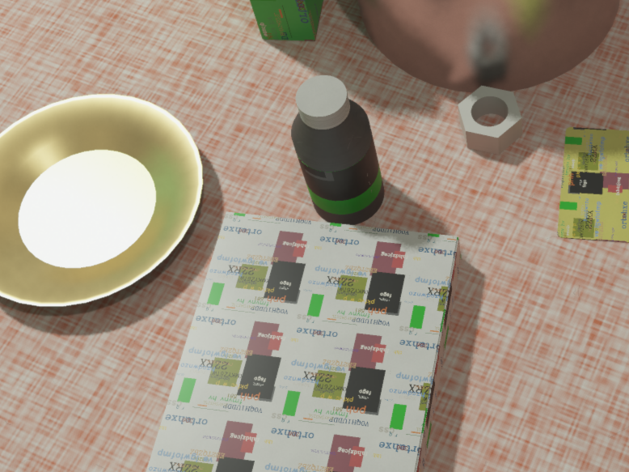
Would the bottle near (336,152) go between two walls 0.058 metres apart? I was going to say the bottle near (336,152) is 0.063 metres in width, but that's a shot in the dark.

yep

